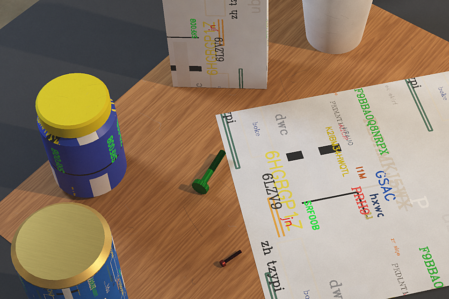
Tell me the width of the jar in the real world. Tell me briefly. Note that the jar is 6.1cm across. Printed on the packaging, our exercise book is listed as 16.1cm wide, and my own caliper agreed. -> For the jar, the width is 6.1cm.
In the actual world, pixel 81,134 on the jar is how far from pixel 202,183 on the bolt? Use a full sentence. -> A straight line from pixel 81,134 on the jar to pixel 202,183 on the bolt would be 11.5cm long.
